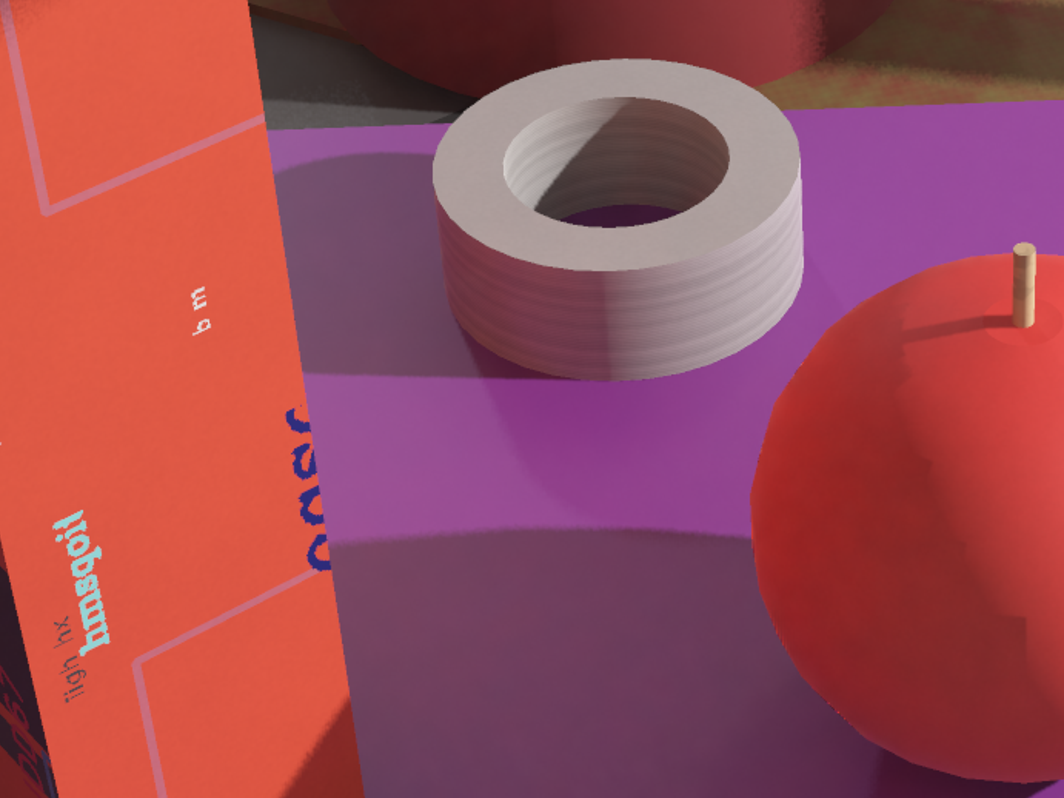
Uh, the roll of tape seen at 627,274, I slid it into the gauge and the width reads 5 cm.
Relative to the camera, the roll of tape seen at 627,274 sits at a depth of 47.6 cm.
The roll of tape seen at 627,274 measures 5 cm across.
